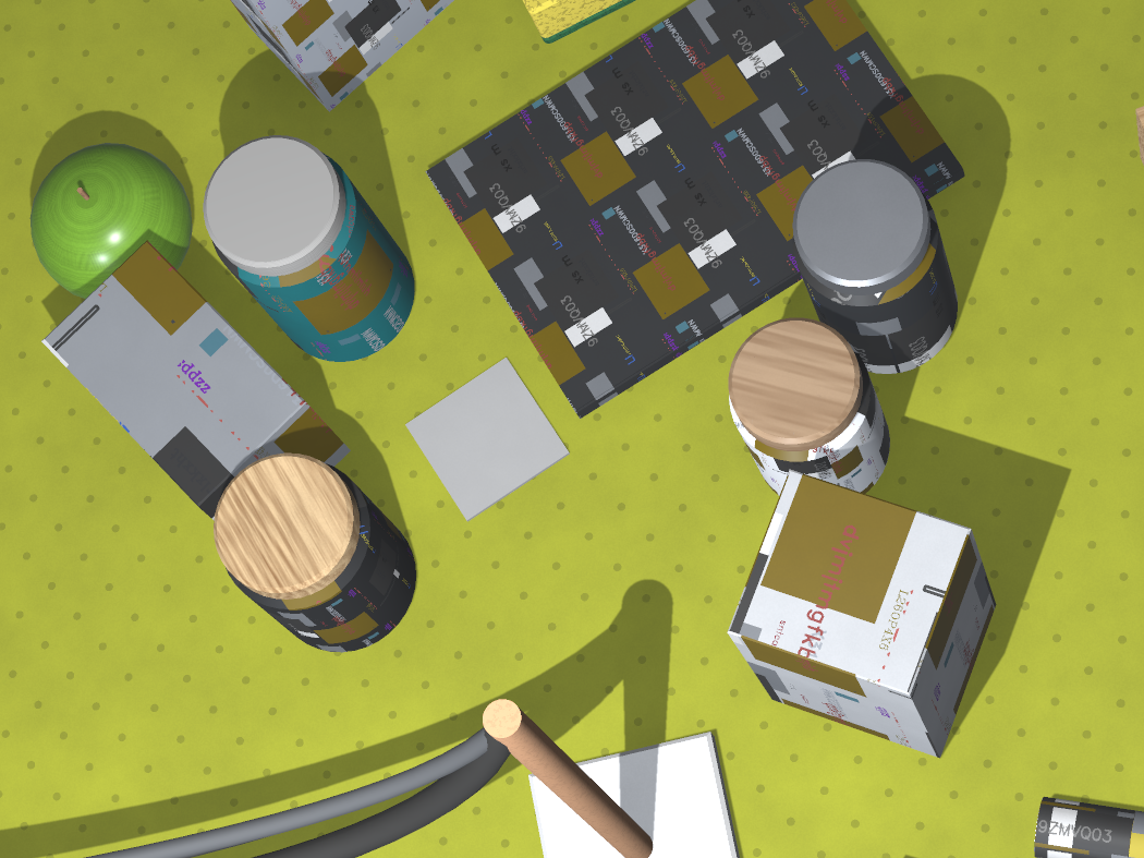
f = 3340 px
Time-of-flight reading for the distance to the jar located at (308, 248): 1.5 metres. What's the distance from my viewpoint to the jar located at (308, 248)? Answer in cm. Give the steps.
Depth: about 150.0 cm (from the question)
There's nothing to calculate: the depth is 150.0 cm.
